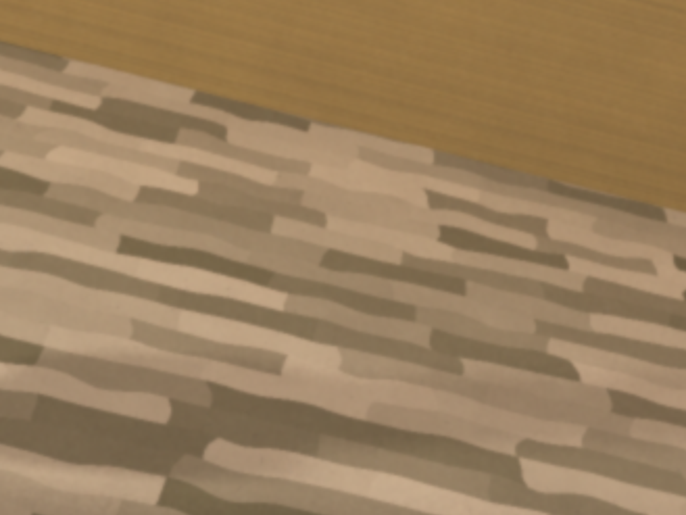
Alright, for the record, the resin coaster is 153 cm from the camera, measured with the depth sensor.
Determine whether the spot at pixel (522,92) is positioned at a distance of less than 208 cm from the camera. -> Yes
